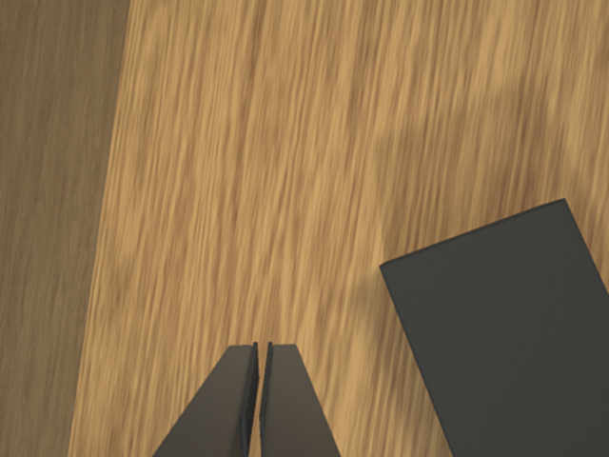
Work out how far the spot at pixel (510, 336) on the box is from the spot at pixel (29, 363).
~131 cm
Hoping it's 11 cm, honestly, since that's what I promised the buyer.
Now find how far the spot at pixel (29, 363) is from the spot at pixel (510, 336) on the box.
~131 cm
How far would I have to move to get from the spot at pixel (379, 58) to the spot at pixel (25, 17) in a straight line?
~135 cm
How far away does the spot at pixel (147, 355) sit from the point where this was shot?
~23 cm
